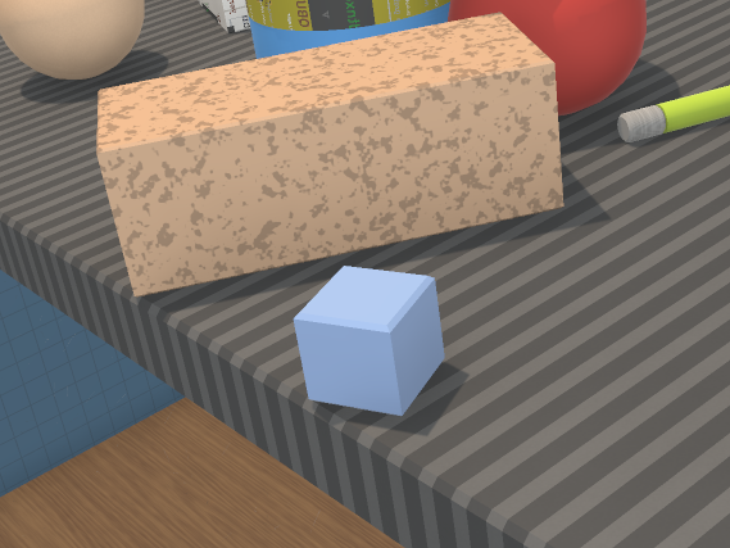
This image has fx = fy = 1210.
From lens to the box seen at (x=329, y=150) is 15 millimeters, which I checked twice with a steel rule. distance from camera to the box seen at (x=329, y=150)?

Roughly 355 millimeters. The 15 millimeters figure must have the wrong number or unit.

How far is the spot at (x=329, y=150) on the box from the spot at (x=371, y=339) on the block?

88 millimeters or so.

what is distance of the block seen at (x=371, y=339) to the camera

284 millimeters from the camera.

